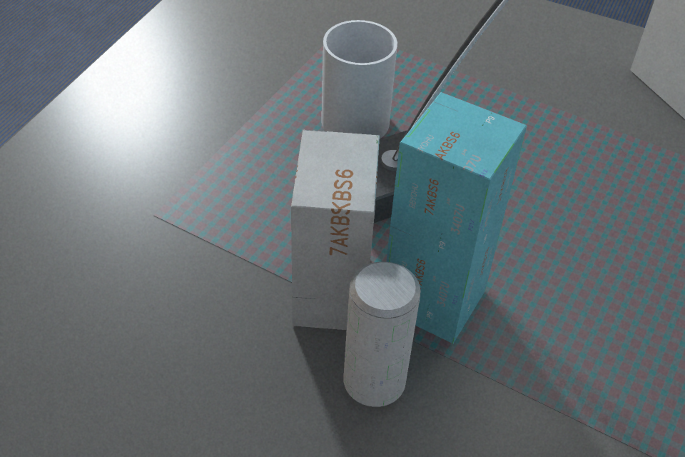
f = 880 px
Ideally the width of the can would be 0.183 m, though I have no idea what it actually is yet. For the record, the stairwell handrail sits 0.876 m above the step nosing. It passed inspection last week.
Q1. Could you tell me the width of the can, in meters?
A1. 0.05 m

